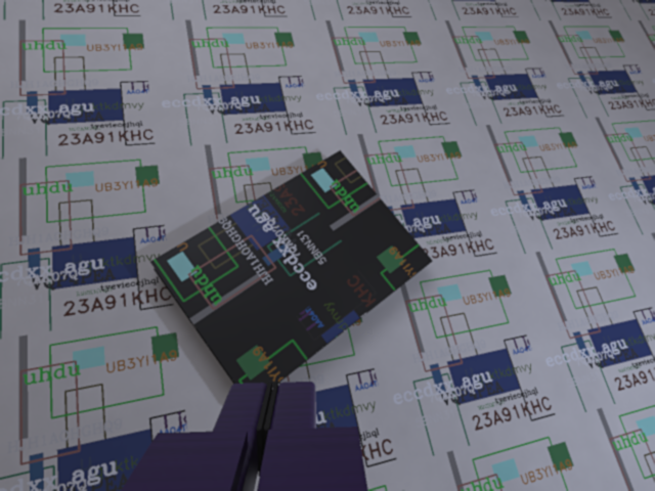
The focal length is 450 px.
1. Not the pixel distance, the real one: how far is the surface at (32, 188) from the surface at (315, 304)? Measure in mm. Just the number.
294
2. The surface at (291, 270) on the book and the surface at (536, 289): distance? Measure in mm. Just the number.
282
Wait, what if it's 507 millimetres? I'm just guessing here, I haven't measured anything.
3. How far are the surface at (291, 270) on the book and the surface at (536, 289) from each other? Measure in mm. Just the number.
282
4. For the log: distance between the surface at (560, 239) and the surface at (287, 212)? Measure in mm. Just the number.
332
